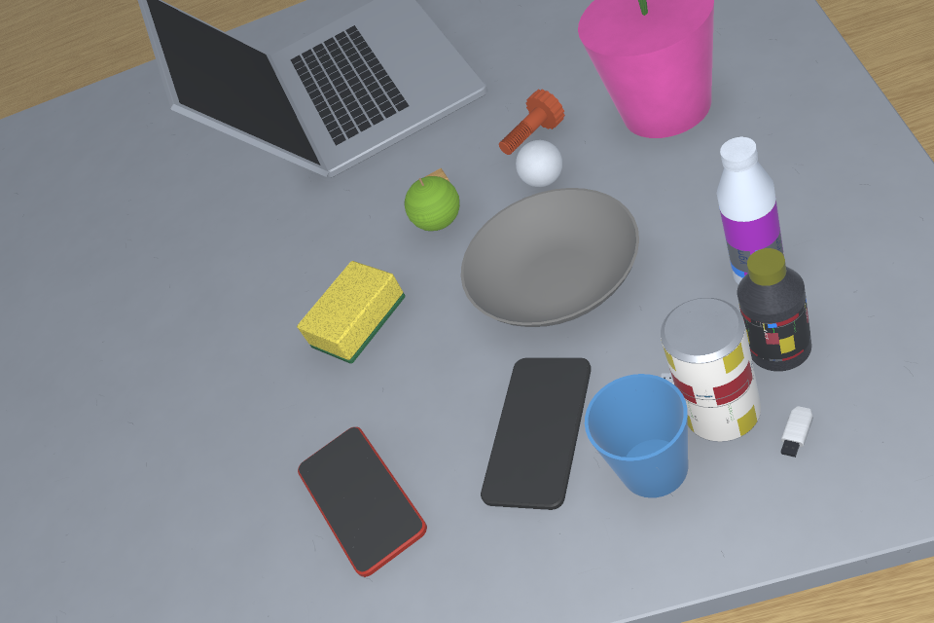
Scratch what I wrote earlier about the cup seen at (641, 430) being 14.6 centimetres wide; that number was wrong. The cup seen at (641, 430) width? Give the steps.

Depth ≈ 79.3 cm
Edges: (588, 436), (687, 436)
Apparent span = 687 - 588 = 99 px
Focal length ≈ 990 px
Actual span = depth · apparent span / focal length = 79.3 · 99 / 990 = 7.9 cm
